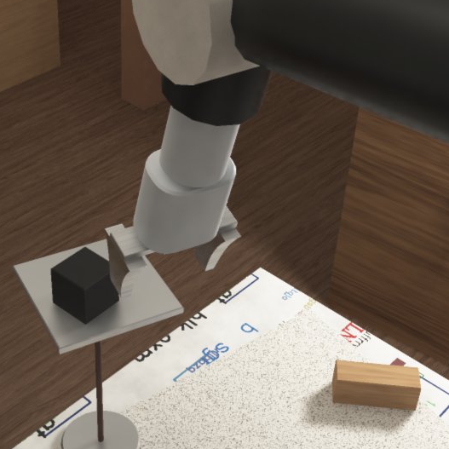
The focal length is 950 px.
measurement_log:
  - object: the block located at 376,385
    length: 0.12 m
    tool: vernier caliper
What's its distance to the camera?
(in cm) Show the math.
True span ≈ 12.0 cm (given)
Opposite edges: (332, 381), (420, 389)
Span in pixels = √((420 - 332)² + (389 - 381)²) = 88 px
Depth = focal length × true span / span in pixels = 950 × 12.0 / 88 = 129.5 cm
